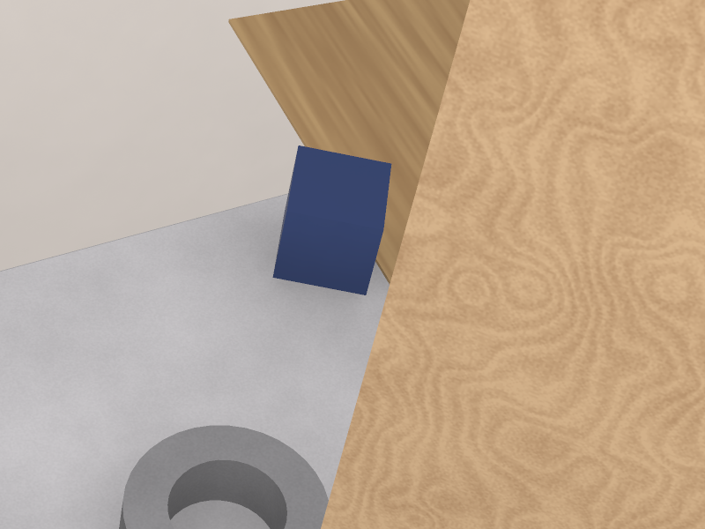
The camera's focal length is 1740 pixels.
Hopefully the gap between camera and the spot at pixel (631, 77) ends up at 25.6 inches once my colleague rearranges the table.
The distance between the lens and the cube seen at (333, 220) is 20.7 inches.
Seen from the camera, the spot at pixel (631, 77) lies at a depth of 9.8 inches.
